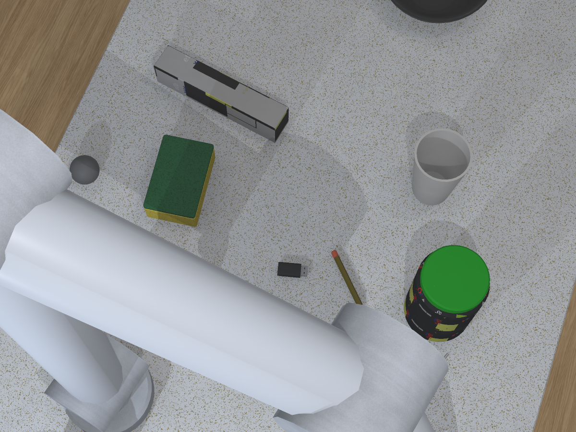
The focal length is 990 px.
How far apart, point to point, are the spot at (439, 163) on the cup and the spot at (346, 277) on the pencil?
About 201 millimeters apart.
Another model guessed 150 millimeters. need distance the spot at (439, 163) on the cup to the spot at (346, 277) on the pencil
That's roughly 201 millimeters.
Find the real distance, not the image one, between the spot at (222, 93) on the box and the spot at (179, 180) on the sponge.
Estimated: 136 millimeters.
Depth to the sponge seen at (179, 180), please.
It's roughly 1304 millimeters from the lens.
